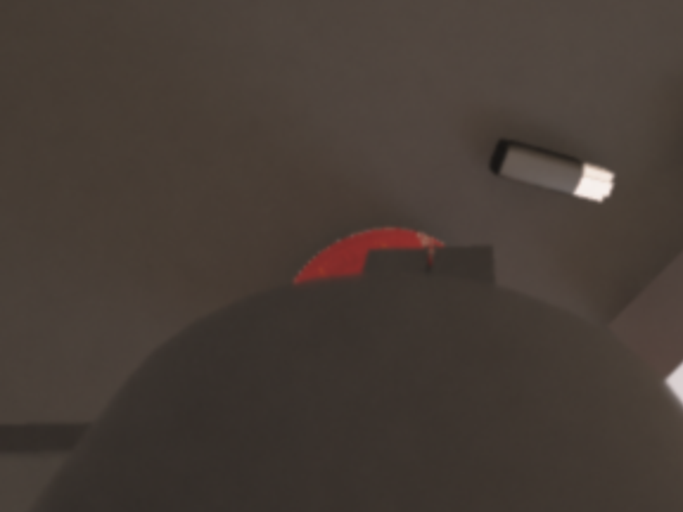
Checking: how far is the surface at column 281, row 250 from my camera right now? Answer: approximately 23.9 centimetres
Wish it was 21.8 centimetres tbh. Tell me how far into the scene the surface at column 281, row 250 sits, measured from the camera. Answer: approximately 23.9 centimetres
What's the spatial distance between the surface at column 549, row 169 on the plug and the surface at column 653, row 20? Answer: approximately 7 centimetres
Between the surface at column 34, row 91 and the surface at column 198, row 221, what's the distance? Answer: approximately 6.1 centimetres
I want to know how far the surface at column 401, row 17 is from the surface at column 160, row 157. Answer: approximately 9 centimetres
